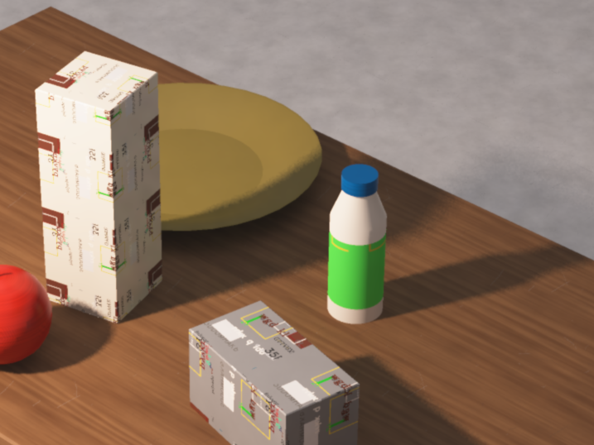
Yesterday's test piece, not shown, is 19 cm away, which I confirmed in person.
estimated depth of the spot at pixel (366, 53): 396 cm
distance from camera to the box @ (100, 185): 181 cm
